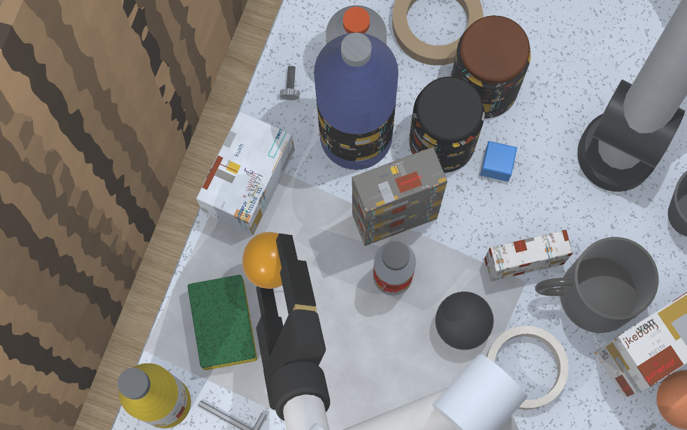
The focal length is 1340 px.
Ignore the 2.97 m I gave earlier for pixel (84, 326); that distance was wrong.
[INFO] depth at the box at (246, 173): 1.54 m
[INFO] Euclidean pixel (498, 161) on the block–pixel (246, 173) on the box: 0.3 m
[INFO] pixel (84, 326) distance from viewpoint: 2.18 m
